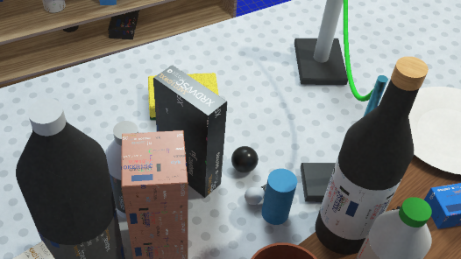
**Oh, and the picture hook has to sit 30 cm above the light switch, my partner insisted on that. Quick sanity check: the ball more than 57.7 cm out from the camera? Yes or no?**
Yes.

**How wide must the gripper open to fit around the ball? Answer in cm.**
About 3.8 cm.

